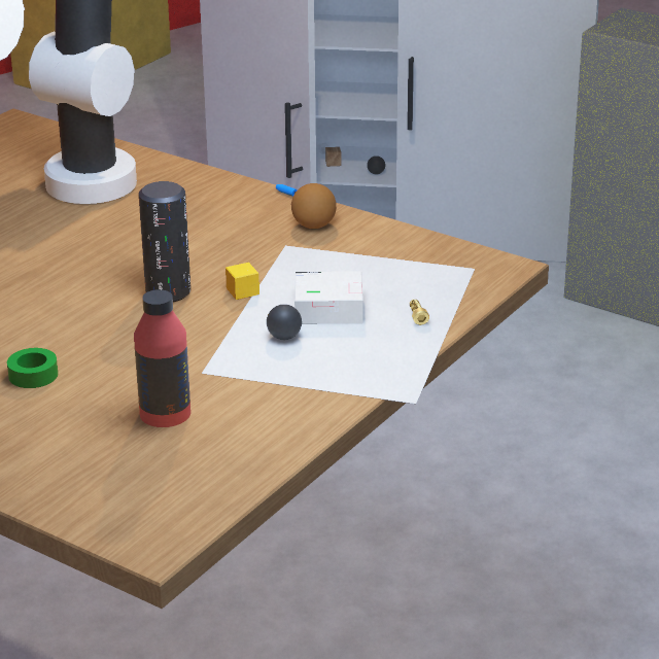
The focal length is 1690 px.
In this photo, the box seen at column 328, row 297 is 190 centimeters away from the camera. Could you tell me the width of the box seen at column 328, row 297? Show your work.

Depth ≈ 190.0 cm (as stated)
Edges: (295, 297), (361, 297)
Apparent size = 361 - 295 = 66 px
Physical size = depth × apparent size / focal length = 190.0 × 66 / 1690 = 7.4 cm
